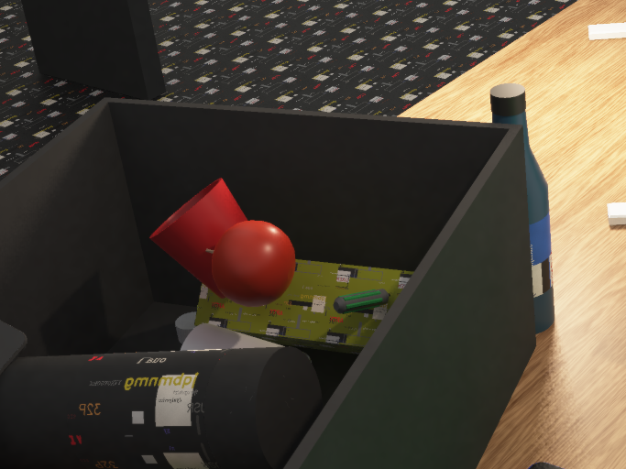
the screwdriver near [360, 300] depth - 1117 mm
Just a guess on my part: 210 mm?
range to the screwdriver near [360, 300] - 1117 mm
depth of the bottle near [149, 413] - 939 mm
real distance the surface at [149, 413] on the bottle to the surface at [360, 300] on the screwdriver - 241 mm
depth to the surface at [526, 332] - 1200 mm
